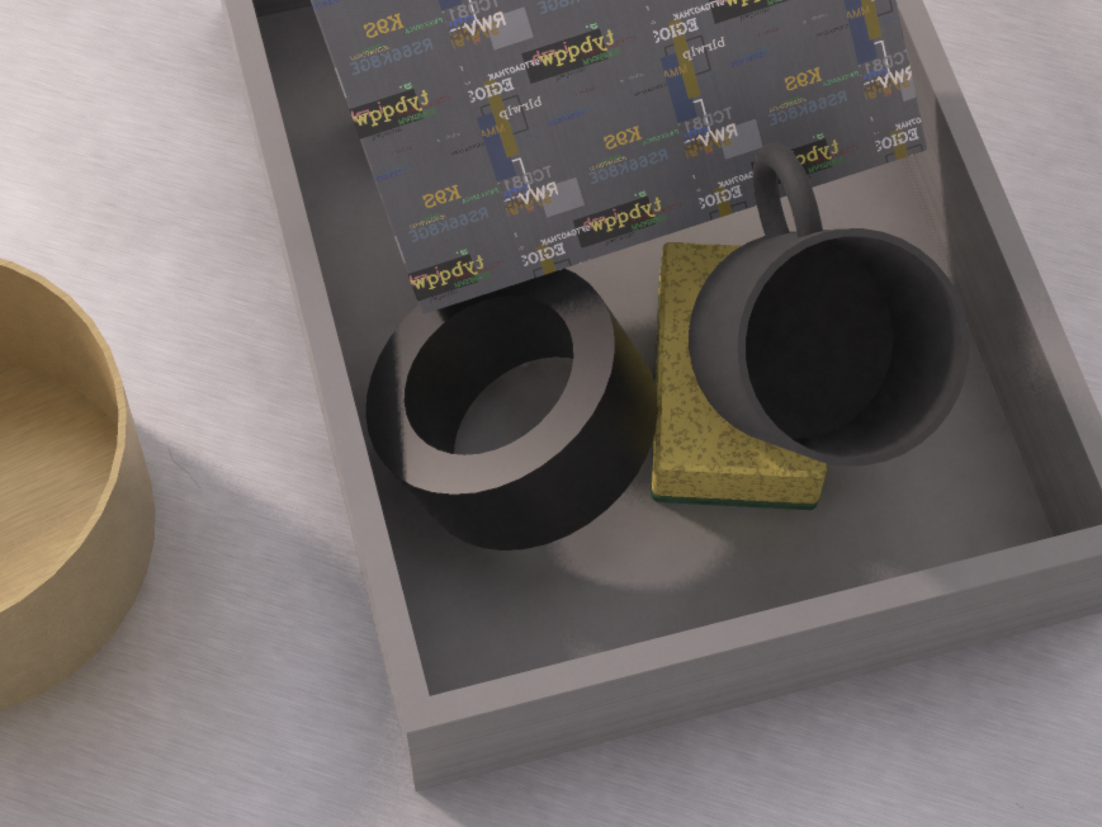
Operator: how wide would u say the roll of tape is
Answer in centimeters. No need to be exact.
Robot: 11 cm
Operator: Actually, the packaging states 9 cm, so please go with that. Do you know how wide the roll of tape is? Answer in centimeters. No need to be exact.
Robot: 9 cm
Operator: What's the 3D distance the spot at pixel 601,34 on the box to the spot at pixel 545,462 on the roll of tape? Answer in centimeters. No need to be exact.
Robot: 14 cm
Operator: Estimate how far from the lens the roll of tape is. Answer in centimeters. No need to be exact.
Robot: 73 cm
